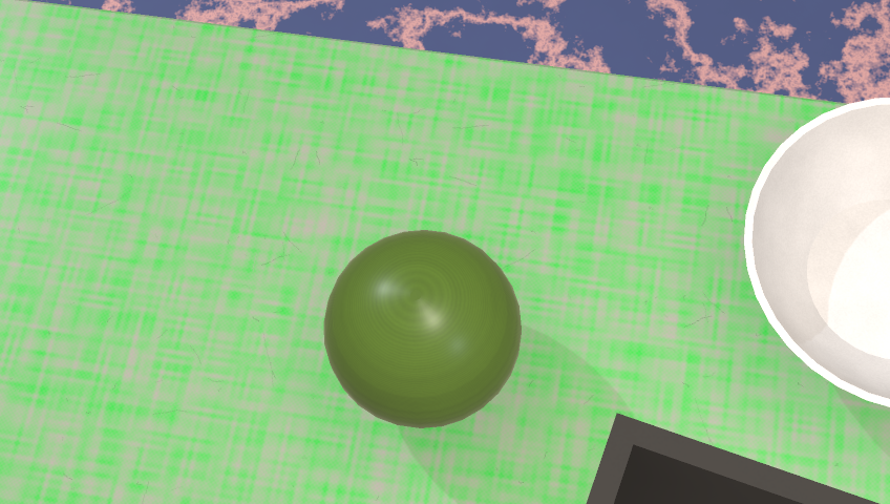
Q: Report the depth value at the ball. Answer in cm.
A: 45 centimetres
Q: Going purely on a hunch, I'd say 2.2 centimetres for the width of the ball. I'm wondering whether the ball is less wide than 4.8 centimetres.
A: no
